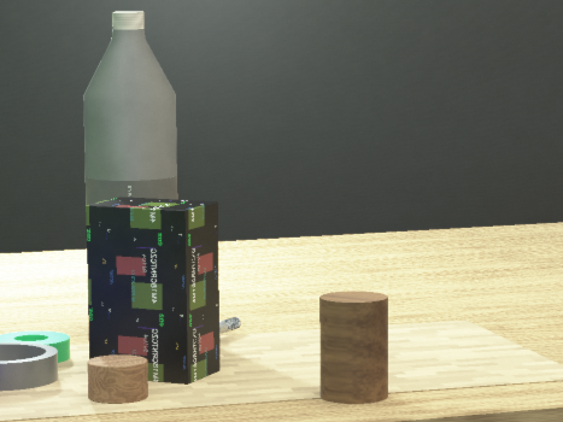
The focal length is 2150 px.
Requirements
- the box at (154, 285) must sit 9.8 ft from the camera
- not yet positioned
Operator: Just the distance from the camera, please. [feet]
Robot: 6.1 ft
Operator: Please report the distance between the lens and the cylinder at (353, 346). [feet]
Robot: 5.8 ft
